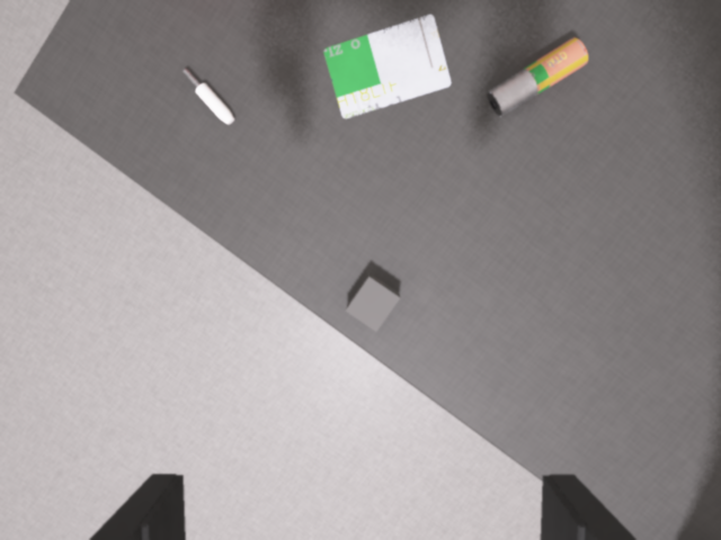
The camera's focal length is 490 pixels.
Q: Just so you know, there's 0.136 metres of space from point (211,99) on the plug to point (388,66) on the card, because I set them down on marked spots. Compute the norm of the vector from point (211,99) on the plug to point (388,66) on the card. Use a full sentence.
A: The vector from point (211,99) on the plug to point (388,66) on the card has a length of 0.136 metres.
